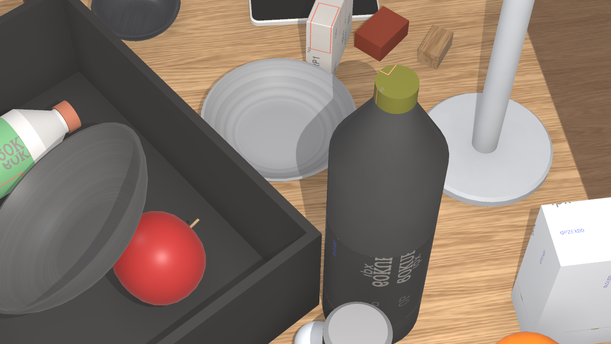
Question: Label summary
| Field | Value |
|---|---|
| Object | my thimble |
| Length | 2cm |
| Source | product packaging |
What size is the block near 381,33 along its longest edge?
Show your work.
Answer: Depth ≈ 114.4 cm
Endpoints: (363, 51), (399, 15)
Size in pixels = √((399 - 363)² + (51 - 15)²) = 51 px
Focal length ≈ 1070 px
True size = depth · size in pixels / focal length = 114.4 · 51 / 1070 = 5.5 cm
